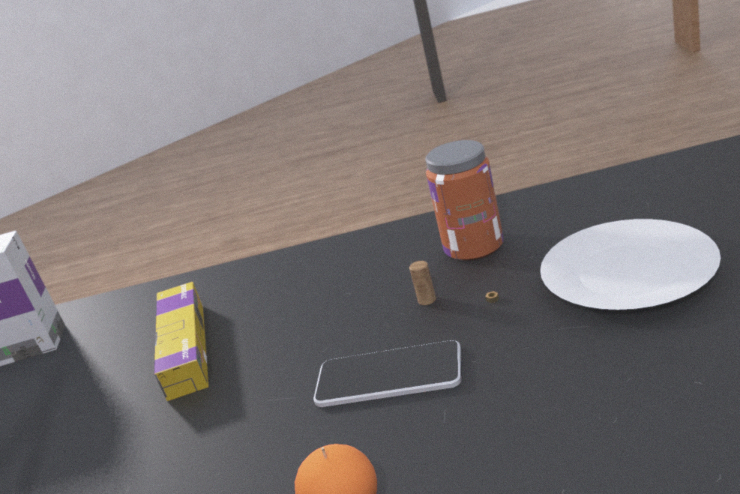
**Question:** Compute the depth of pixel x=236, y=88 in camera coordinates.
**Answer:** About 436.3 cm

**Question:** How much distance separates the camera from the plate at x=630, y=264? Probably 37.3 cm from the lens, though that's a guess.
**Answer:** About 89.2 cm

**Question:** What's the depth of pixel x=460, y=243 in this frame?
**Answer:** About 98.3 cm

